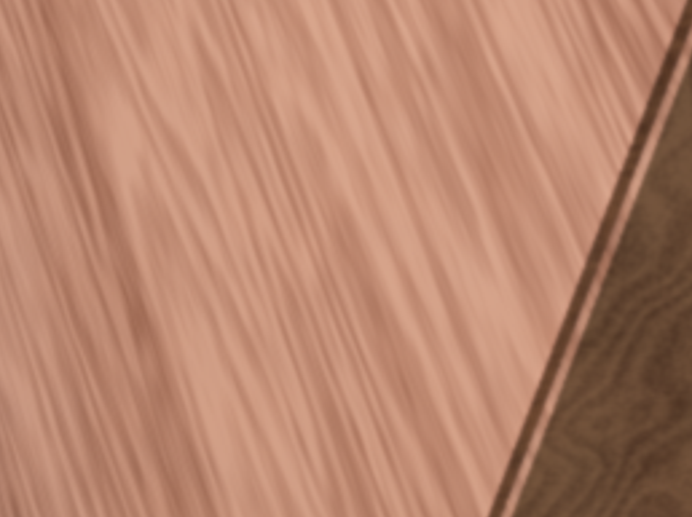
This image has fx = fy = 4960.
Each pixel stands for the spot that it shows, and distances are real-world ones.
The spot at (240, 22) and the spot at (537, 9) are 19.8 cm apart.
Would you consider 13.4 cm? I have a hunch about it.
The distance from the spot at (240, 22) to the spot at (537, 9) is 19.8 cm.
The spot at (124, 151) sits 138.7 cm from the camera.
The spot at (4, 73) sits 149.7 cm from the camera.
